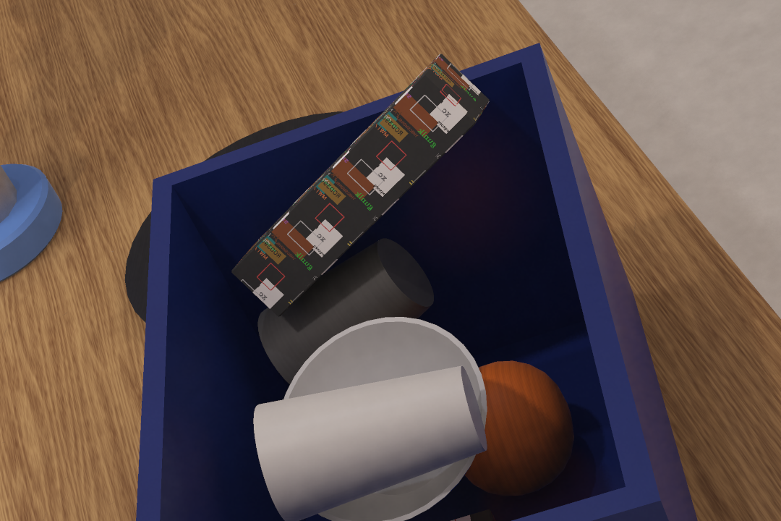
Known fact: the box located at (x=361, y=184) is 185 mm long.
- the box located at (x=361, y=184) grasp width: 42 mm.
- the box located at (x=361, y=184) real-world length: 185 mm.
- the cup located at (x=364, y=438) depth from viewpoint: 928 mm.
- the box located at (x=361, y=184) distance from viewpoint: 1039 mm.
